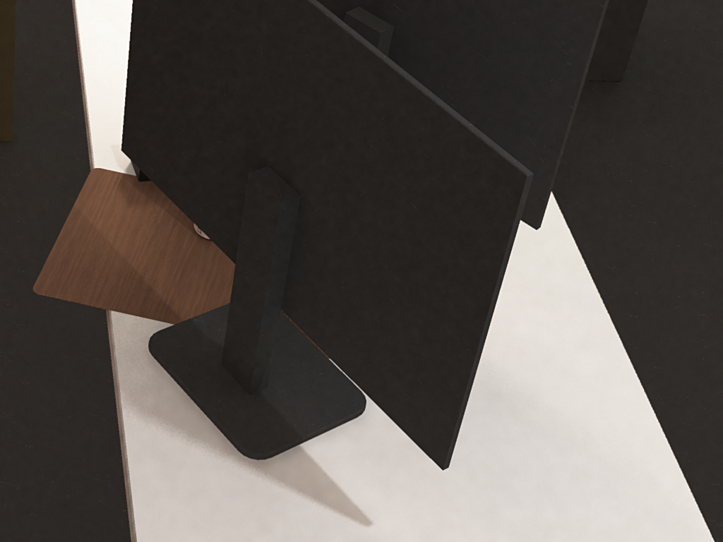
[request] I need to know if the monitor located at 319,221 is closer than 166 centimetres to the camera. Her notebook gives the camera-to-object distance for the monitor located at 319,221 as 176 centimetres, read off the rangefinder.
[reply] No
